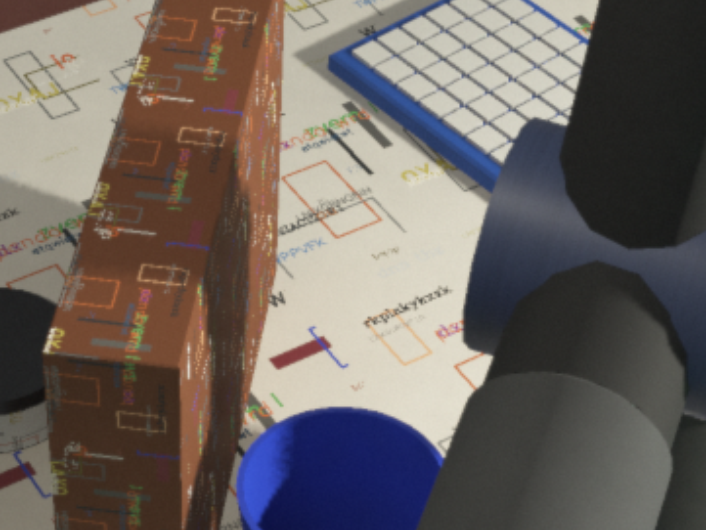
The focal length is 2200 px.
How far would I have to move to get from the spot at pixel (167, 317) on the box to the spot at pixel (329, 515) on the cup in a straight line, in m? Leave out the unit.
0.163
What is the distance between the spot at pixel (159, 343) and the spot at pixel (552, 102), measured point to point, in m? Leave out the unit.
0.463
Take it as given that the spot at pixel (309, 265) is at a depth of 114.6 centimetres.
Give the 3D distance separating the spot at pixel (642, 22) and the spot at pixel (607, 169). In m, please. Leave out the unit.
0.049
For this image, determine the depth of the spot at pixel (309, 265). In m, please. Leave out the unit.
1.146
